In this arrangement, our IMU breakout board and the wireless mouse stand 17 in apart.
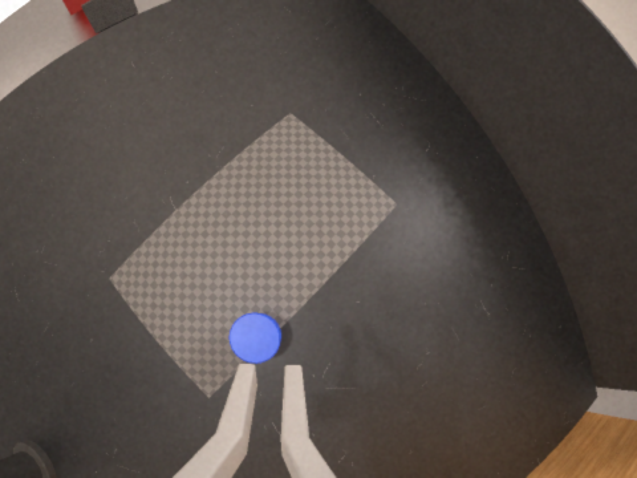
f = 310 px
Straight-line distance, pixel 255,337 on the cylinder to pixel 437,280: 9.6 in.
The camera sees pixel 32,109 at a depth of 15.4 in.
